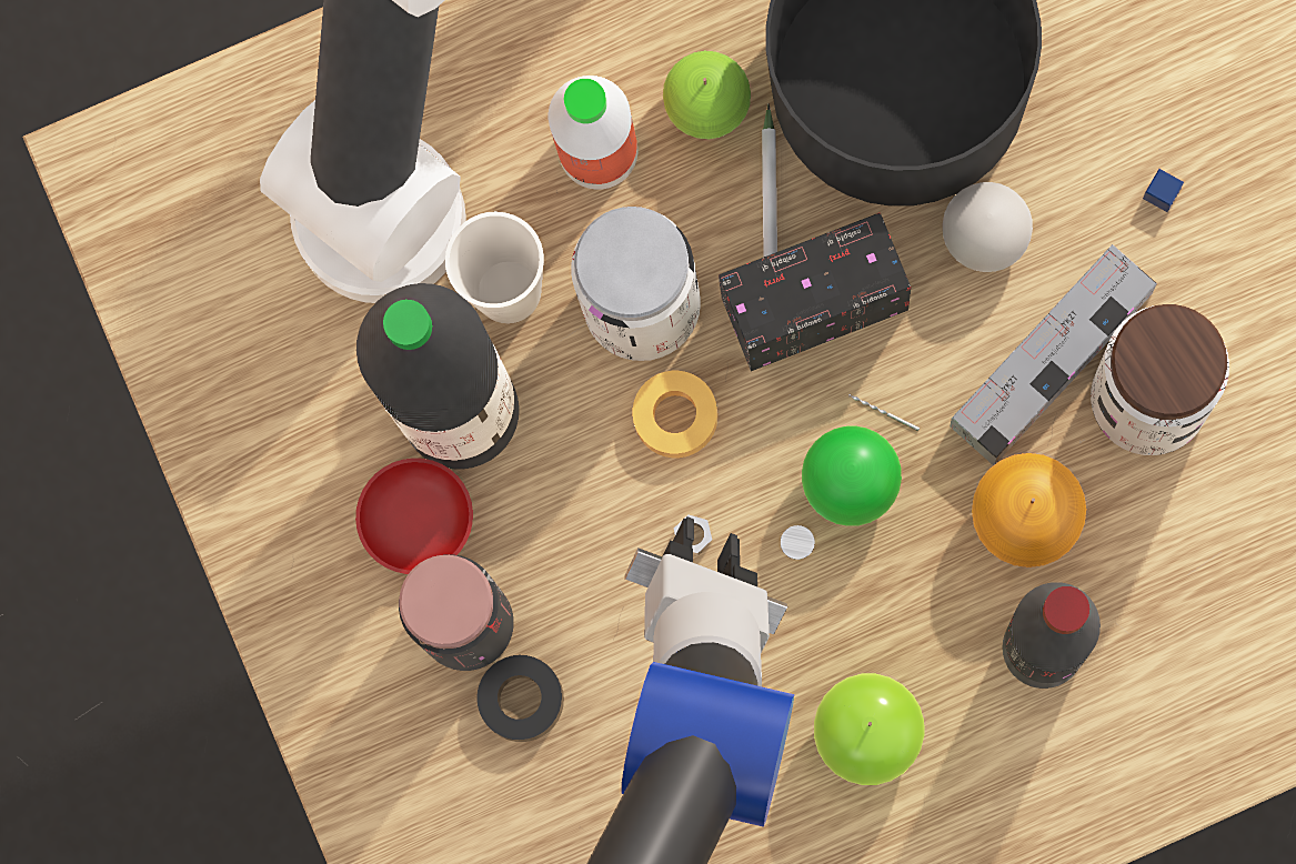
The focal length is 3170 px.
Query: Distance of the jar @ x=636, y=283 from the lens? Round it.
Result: 2.2 meters
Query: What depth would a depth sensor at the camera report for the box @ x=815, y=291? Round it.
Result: 2.3 meters
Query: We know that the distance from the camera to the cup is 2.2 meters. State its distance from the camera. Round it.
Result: 2.2 meters
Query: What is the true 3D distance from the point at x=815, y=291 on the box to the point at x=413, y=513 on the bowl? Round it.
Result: 0.3 meters
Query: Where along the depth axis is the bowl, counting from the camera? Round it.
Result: 2.2 meters
